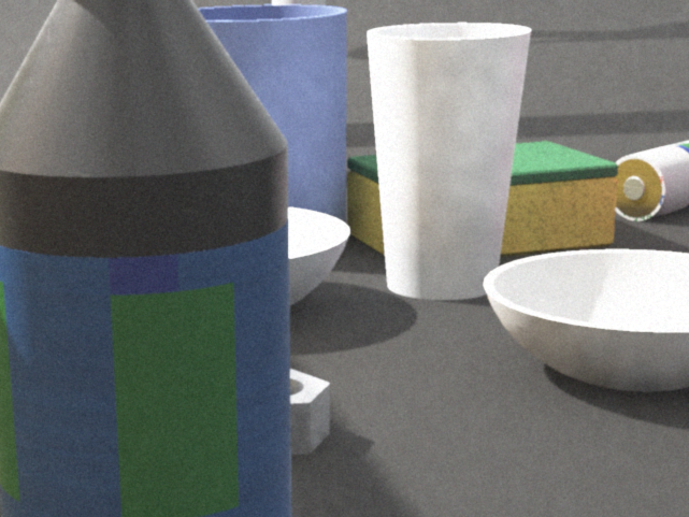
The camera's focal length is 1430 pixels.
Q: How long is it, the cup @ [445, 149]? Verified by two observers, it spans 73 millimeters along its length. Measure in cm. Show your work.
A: Physical size ~ 7.3 cm (given)
There's nothing to calculate: the length is 7.3 cm.
